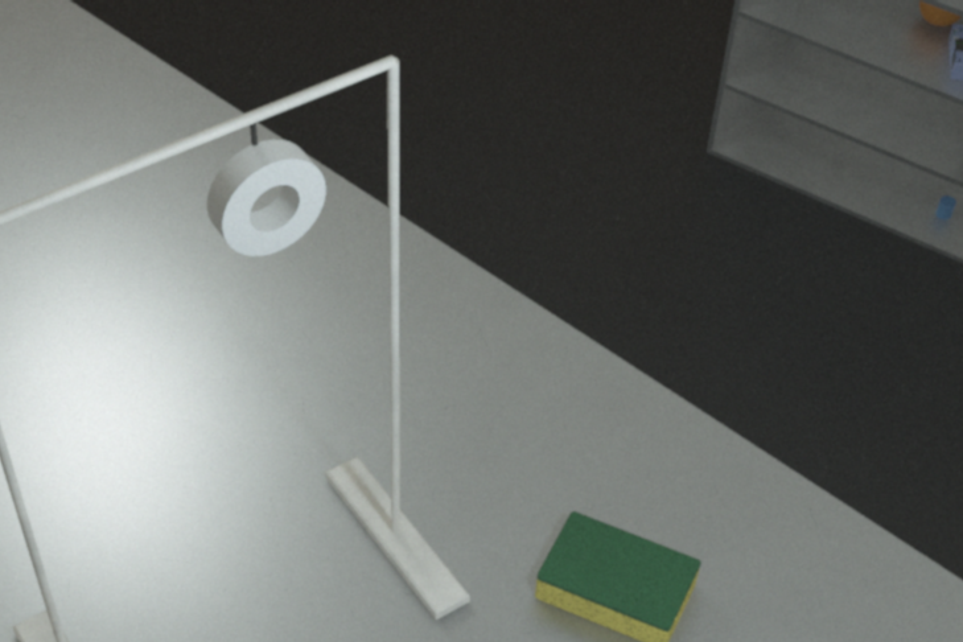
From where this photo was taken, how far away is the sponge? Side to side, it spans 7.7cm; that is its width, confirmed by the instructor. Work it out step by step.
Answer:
Real span ~ 7.7 cm (as stated)
Endpoints: (599, 622), (634, 535)
Span in pixels = sqrt((634 - 599)**2 + (622 - 535)**2) = 94 px
Focal length ~ 1630 px
Distance = focal length * real span / span in pixels = 1630 * 7.7 / 94 = 133.5 cm
